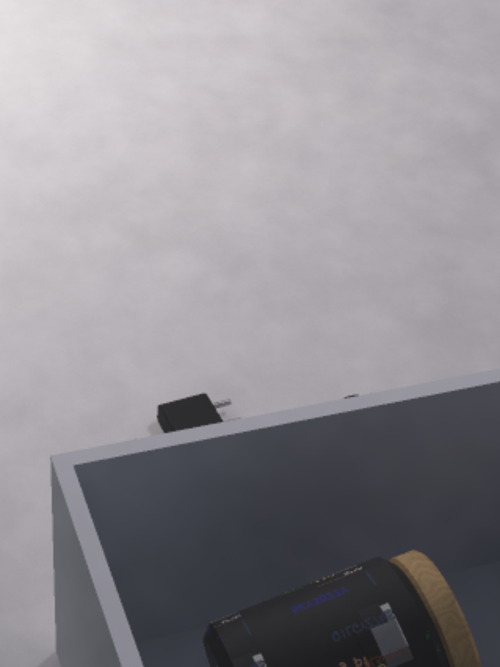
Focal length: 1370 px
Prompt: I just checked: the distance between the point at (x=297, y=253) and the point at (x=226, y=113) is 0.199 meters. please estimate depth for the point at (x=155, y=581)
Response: roughly 0.766 meters

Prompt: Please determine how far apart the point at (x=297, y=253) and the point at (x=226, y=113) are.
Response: 0.199 meters

